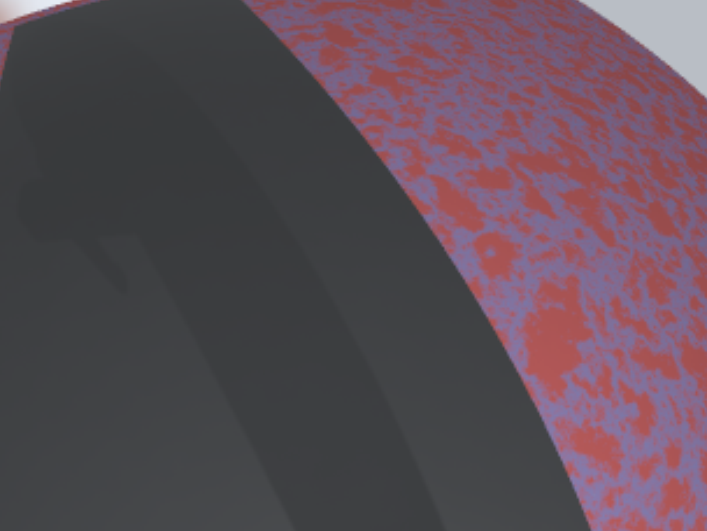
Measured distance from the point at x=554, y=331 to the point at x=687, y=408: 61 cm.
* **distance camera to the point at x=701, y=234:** 217.2 cm
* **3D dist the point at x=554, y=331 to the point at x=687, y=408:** 61 cm
